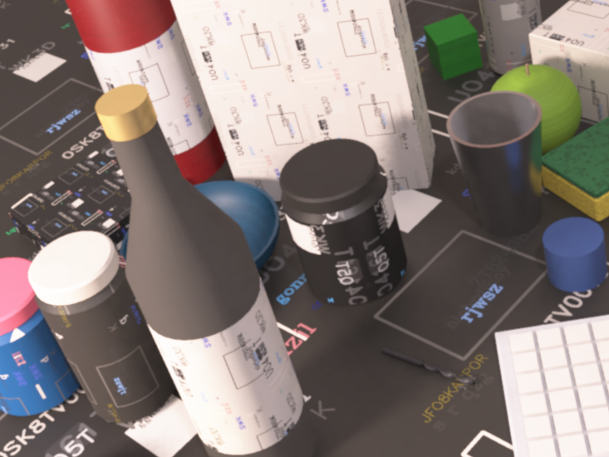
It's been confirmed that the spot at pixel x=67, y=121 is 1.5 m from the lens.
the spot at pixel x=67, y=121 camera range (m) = 1.5
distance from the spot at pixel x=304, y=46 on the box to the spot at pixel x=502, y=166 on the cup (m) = 0.227
